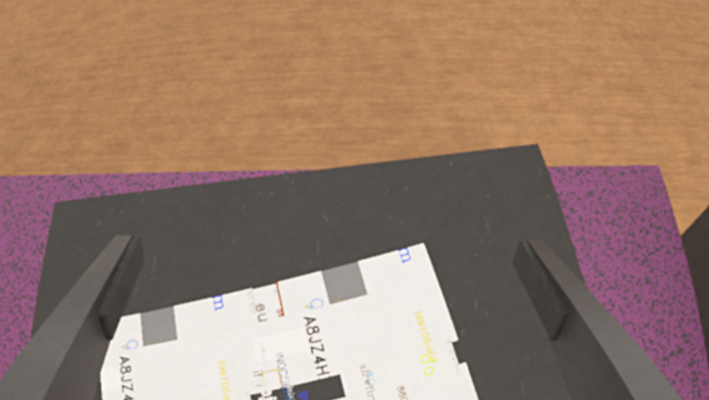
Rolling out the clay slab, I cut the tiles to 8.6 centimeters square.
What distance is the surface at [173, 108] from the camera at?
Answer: 174 centimeters.
